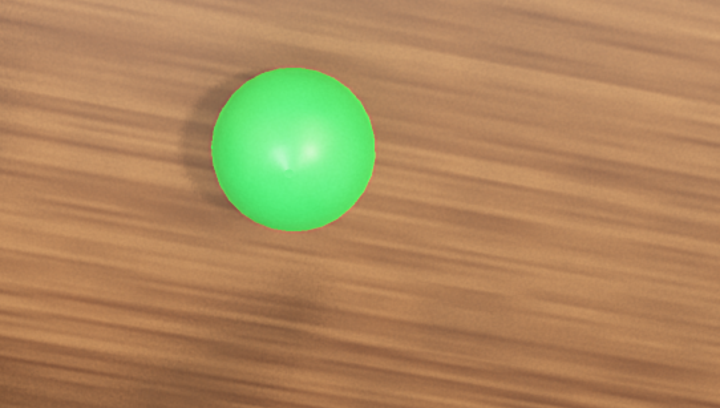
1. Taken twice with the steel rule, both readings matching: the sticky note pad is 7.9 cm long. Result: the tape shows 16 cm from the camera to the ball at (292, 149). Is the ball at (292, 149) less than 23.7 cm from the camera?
Yes.
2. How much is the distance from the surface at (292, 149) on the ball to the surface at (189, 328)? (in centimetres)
6.9 cm
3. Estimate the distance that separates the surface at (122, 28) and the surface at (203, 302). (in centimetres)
Straight line: 6.7 cm.
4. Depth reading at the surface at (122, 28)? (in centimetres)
The camera is 18.5 cm from the surface at (122, 28).
